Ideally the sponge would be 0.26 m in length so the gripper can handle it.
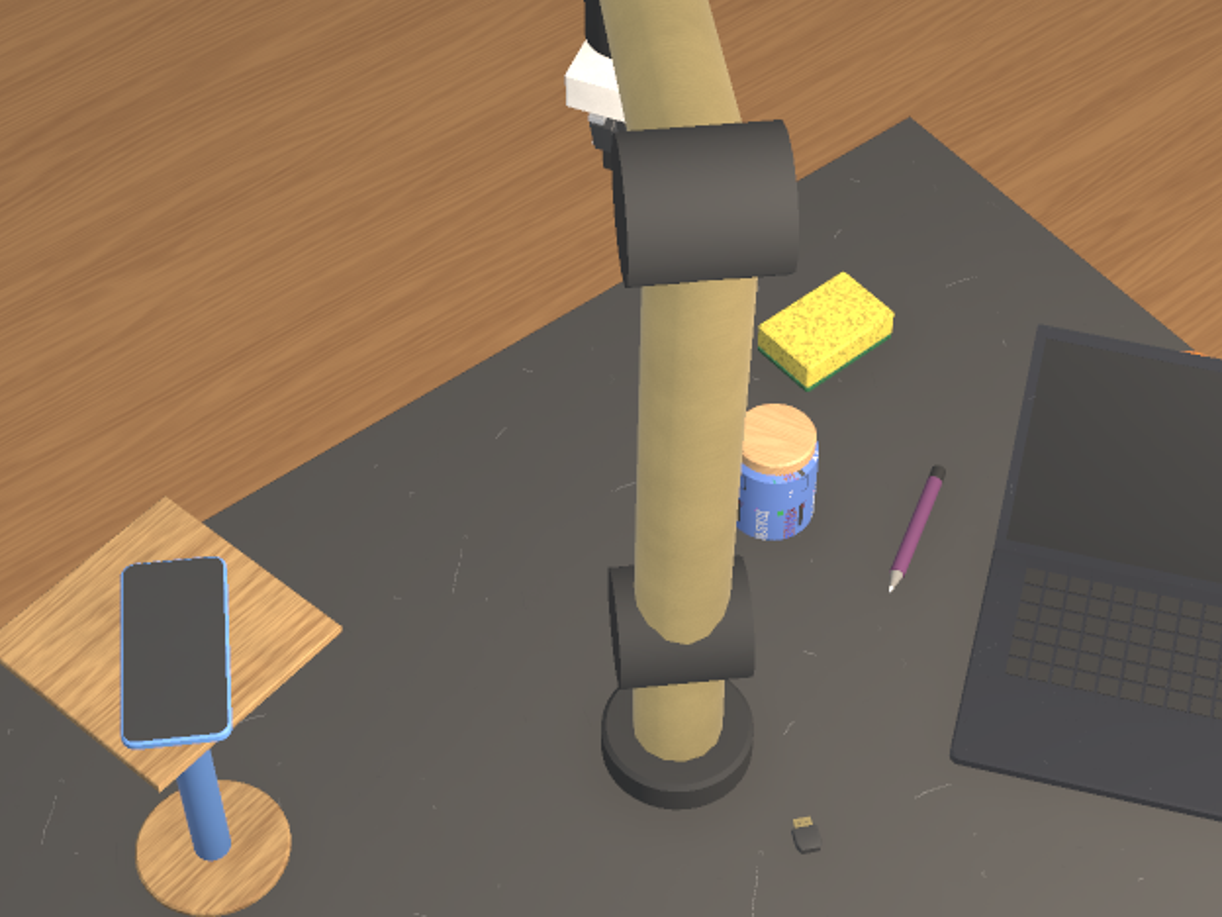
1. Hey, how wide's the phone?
0.07 m
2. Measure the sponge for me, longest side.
0.11 m
